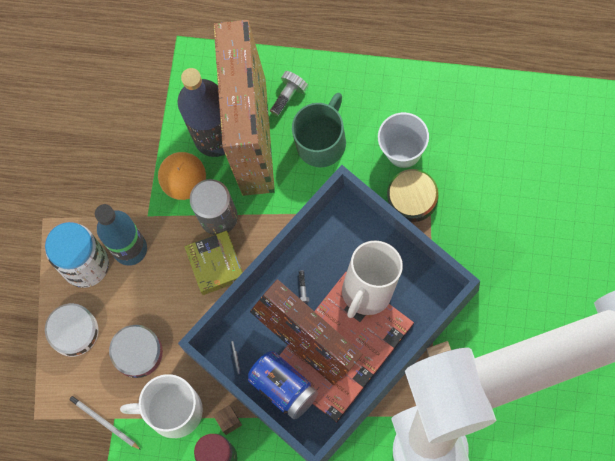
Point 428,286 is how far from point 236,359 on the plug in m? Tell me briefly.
Somewhere around 0.34 metres.
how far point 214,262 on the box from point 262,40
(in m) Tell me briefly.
About 1.15 metres, straight-line.
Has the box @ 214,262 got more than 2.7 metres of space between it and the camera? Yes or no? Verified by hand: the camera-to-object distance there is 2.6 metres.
no
